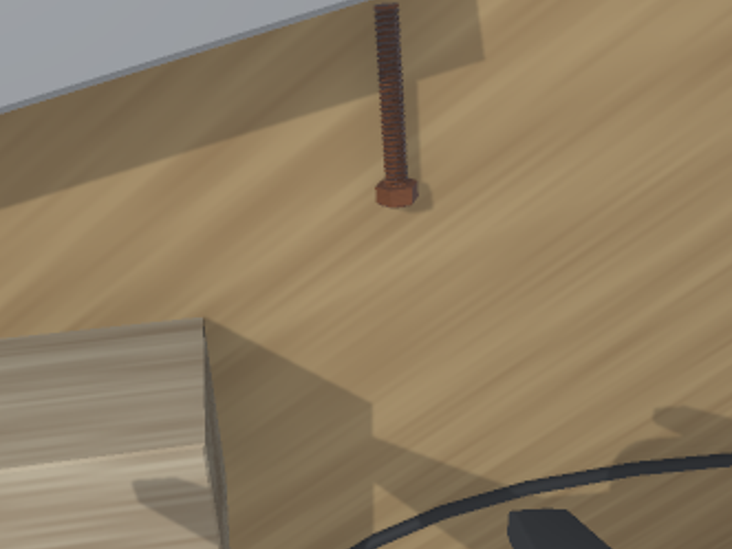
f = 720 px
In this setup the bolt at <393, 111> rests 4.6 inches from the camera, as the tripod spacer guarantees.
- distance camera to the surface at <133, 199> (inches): 4.7
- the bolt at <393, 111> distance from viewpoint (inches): 4.6
